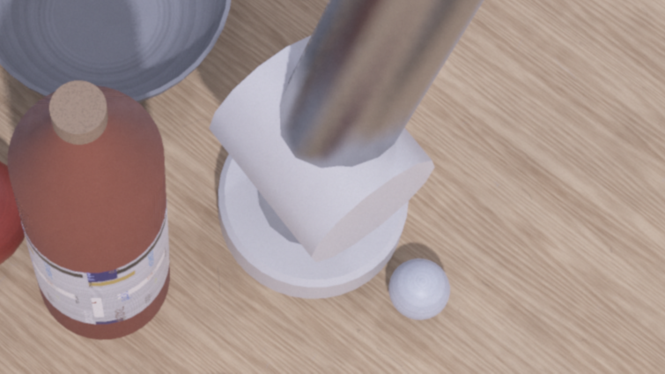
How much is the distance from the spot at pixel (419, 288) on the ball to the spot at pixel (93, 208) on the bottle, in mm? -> 290 millimetres
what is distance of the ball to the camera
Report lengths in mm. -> 1277 millimetres
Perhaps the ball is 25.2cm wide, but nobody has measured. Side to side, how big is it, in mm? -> 39 millimetres
